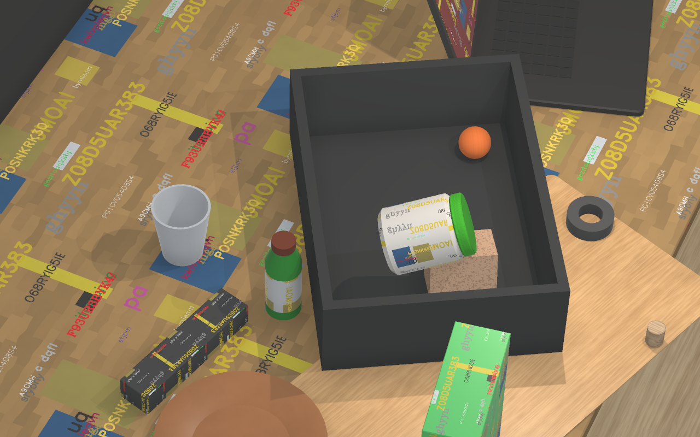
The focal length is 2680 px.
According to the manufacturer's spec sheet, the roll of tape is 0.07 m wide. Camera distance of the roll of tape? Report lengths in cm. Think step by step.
Physical size ≈ 7.0 cm (from the question)
Opposite edges: (566, 215), (613, 221)
Size in pixels = √((613 - 566)² + (221 - 215)²) = 47 px
Distance = focal length × physical size / size in pixels = 2680 × 7.0 / 47 = 399.1 cm
